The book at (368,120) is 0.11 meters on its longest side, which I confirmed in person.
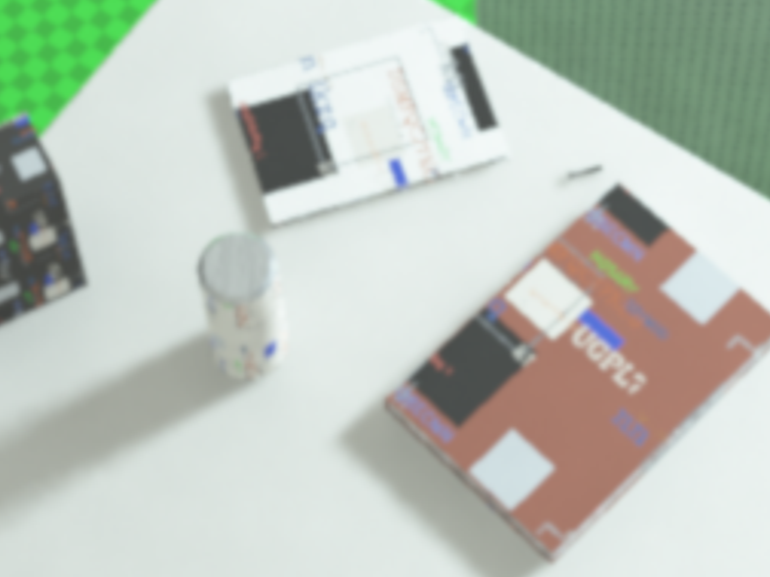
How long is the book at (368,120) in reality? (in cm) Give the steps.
Real span ~ 11.0 cm (your figure)
Answer: 11.0 cm
